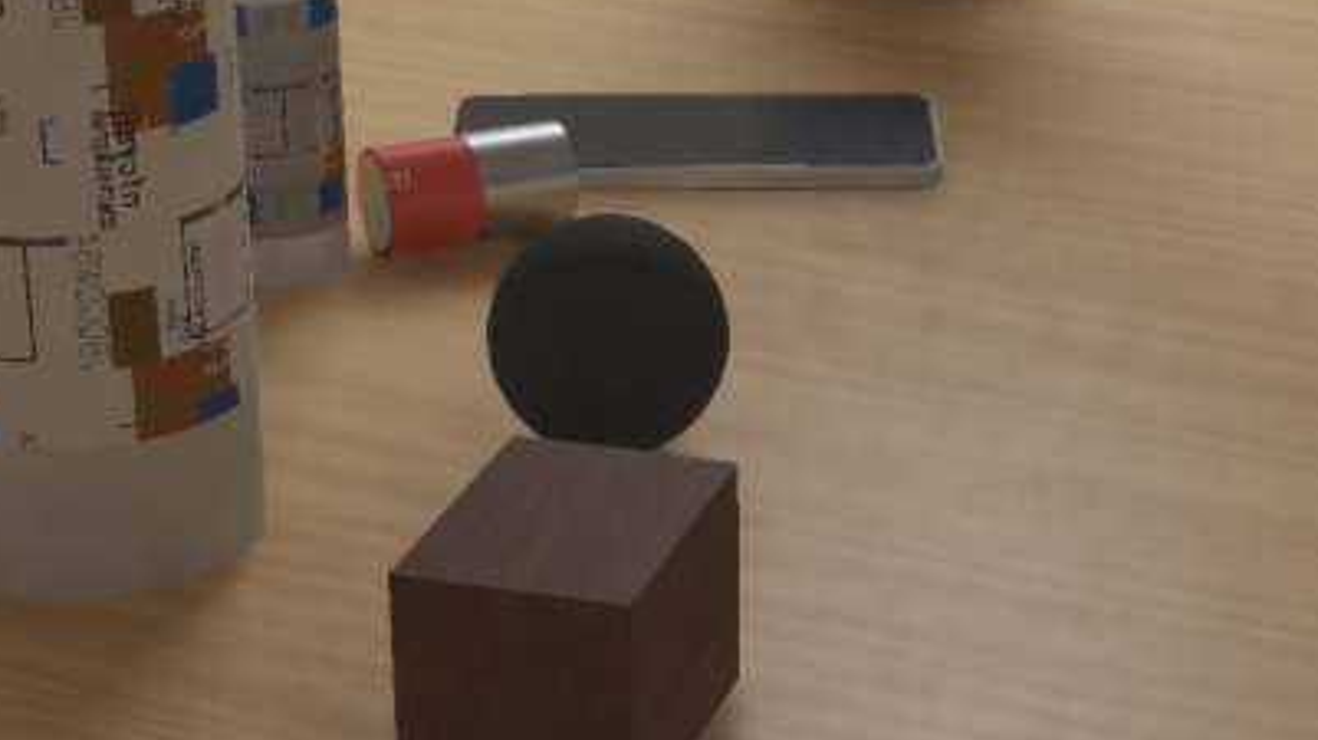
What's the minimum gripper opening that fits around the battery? Approx. 3.2 centimeters
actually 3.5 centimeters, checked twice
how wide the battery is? 3.5 centimeters
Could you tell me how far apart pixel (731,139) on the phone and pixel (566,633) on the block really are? Approx. 49.5 centimeters
